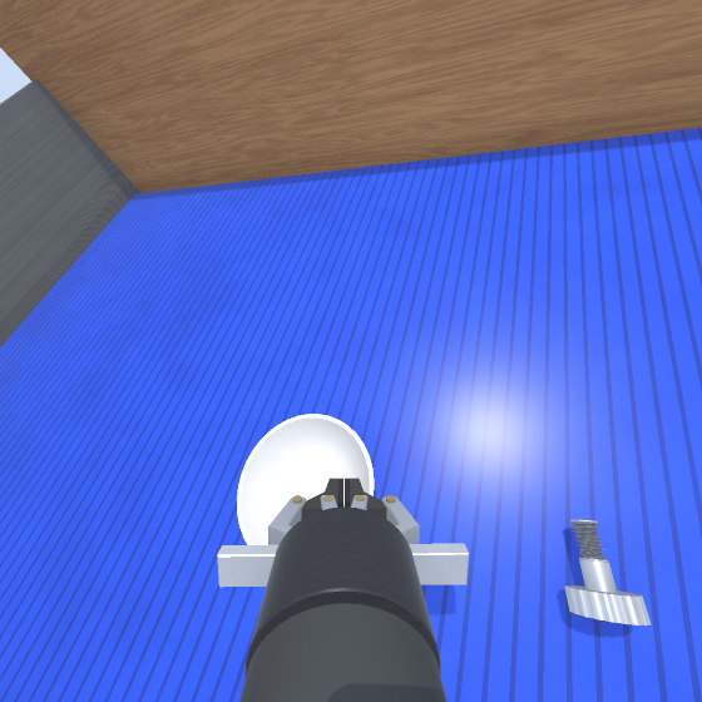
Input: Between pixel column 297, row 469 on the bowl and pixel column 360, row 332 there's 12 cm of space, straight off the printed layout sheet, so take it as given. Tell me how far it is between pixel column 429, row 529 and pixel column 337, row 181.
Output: The vector from pixel column 429, row 529 to pixel column 337, row 181 has a length of 39 cm.
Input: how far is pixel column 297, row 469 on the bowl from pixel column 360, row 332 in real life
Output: The distance from pixel column 297, row 469 on the bowl to pixel column 360, row 332 is 12 cm.
